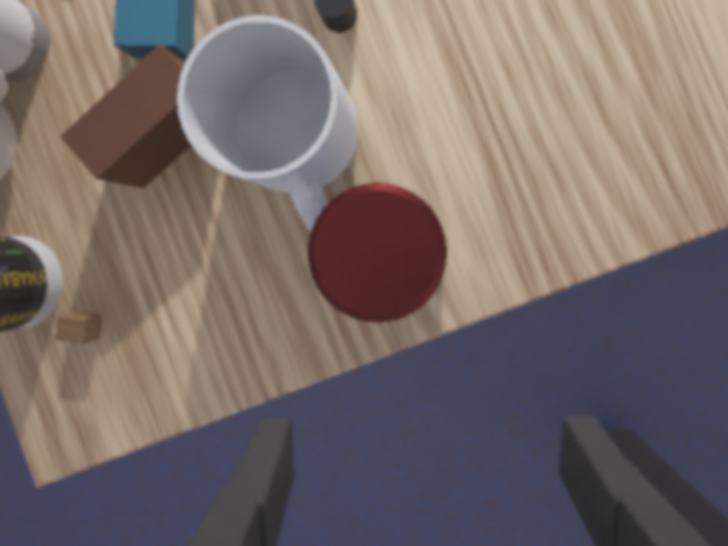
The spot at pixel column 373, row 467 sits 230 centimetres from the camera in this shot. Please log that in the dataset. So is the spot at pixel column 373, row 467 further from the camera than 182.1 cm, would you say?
Yes
